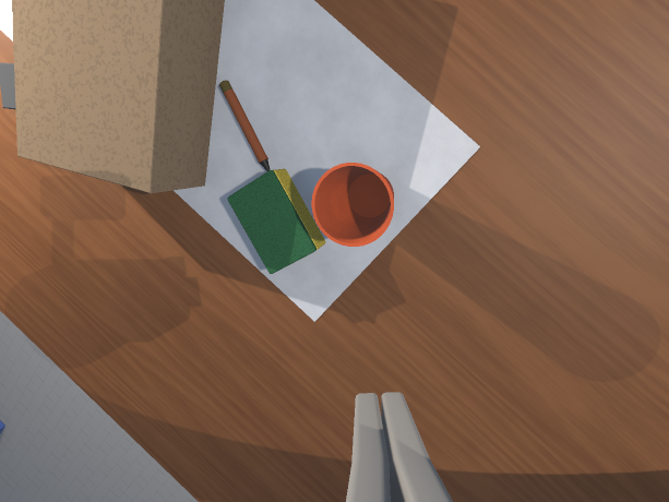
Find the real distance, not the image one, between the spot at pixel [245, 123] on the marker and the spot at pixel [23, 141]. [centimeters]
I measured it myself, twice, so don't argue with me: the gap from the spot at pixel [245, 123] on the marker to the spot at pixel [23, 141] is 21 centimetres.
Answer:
21
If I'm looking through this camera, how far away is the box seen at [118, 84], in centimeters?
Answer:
34
